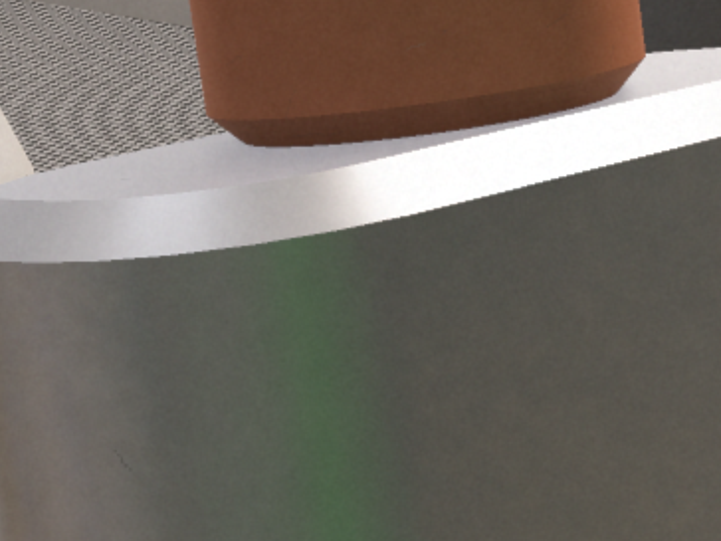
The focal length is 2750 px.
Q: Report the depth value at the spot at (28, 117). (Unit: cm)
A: about 331.9 cm
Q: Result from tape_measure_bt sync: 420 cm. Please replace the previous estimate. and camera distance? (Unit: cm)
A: 420 cm
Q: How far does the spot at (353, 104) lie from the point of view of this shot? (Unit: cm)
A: about 30.1 cm
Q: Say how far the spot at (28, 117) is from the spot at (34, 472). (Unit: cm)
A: about 394.2 cm
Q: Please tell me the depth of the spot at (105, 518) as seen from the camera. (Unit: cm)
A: about 28.6 cm
